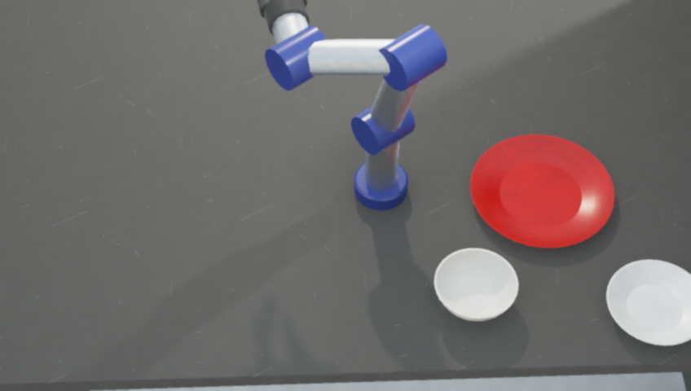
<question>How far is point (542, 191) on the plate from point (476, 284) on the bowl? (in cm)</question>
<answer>24 centimetres</answer>
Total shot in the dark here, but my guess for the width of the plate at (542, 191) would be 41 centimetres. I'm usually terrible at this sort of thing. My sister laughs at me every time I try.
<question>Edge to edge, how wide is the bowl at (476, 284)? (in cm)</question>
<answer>13 centimetres</answer>
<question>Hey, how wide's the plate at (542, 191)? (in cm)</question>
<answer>25 centimetres</answer>
